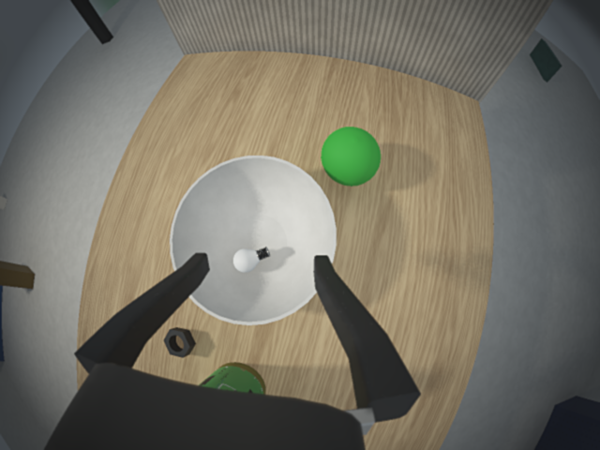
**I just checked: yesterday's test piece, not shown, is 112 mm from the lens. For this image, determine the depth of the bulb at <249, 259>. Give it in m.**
0.236 meters

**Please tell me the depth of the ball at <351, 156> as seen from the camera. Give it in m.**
0.22 meters

